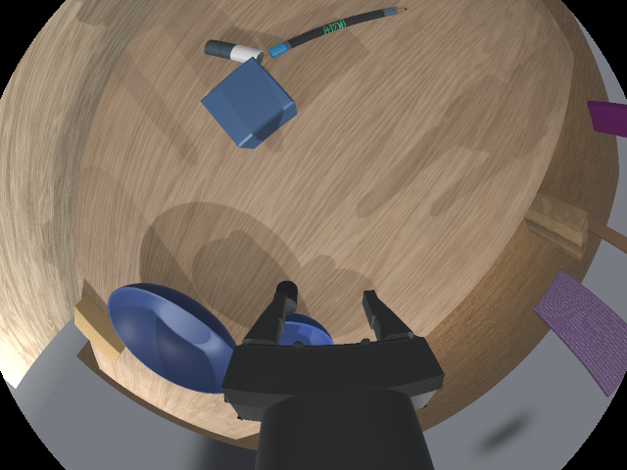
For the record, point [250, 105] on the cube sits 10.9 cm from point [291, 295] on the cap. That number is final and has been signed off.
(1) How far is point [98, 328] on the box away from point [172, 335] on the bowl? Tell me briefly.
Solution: 11.8 cm
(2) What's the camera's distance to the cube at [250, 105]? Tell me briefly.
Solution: The depth is 7.6 cm.
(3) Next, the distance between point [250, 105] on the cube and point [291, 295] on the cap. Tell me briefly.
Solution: 10.9 cm
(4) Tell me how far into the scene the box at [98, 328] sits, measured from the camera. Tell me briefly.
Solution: It's 14.1 cm away.
